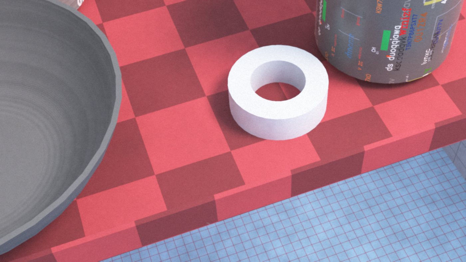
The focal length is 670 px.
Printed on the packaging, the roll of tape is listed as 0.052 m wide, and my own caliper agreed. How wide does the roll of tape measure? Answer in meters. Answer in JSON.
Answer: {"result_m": 0.052}
